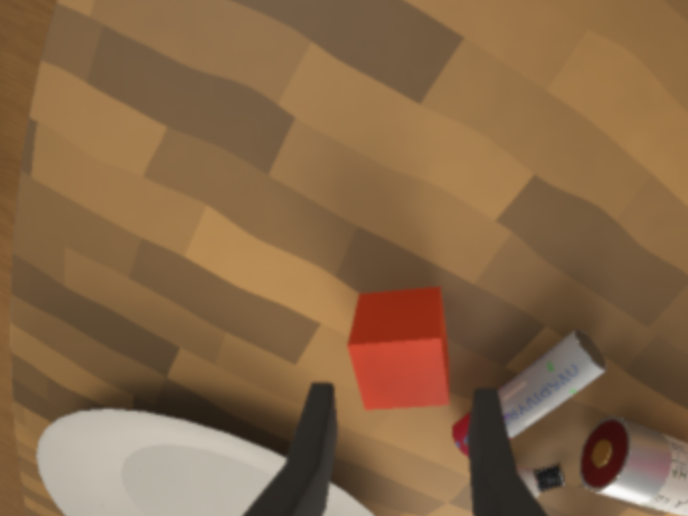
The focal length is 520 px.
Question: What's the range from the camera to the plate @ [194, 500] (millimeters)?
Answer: 262 mm

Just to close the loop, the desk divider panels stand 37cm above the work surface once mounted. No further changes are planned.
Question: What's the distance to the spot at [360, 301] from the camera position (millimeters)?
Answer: 174 mm

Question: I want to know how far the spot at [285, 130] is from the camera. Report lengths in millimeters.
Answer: 153 mm

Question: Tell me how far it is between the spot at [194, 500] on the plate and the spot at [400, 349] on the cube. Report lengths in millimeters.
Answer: 186 mm

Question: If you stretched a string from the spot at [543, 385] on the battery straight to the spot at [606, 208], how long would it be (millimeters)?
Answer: 65 mm

